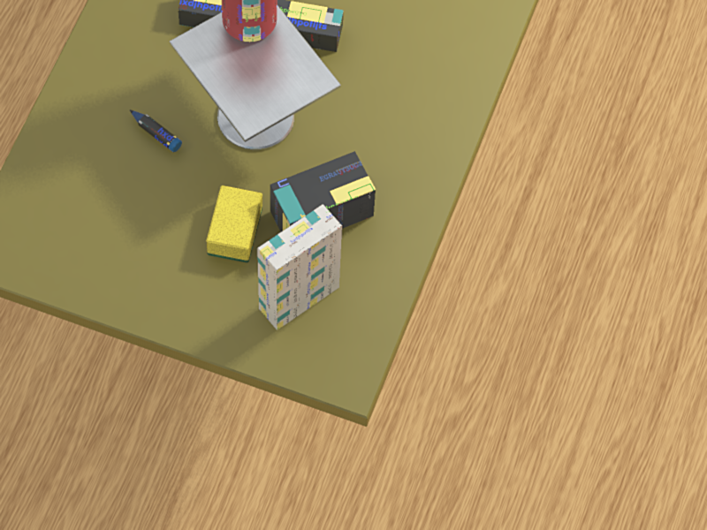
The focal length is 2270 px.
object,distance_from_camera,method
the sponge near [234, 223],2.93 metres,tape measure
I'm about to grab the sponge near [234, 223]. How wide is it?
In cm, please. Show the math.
Distance = 293.0 cm (given)
Edges: (212, 218), (256, 229)
Span in pixels = sqrt((256 - 212)^2 + (229 - 218)^2) = 45 px
Physical span = distance * span in pixels / focal length = 293.0 * 45 / 2270 = 5.8 cm
